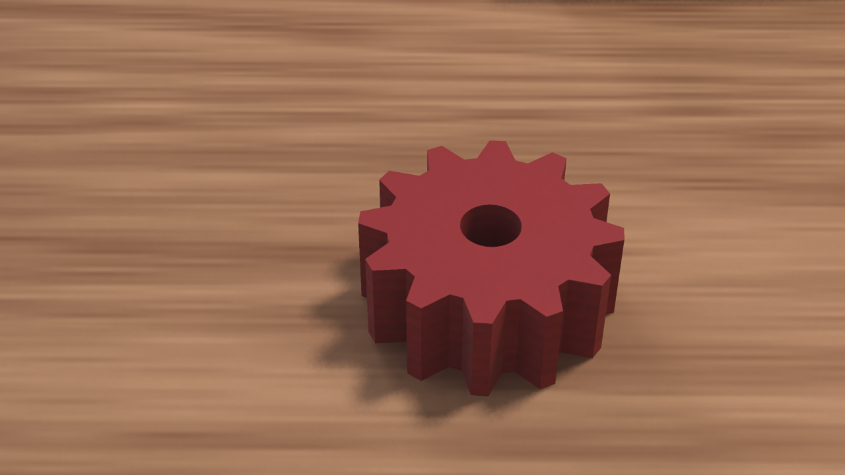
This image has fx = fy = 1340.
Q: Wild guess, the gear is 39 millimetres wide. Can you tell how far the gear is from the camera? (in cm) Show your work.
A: Actual span ≈ 5.3 cm
Opposite edges: (360, 274), (621, 262)
Apparent span = √((621 − 360)² + (274 − 262)²) = 261 px
Distance from the camera = focal length × actual span ÷ apparent span = 1340 × 5.3 ÷ 261 = 27.2 cm
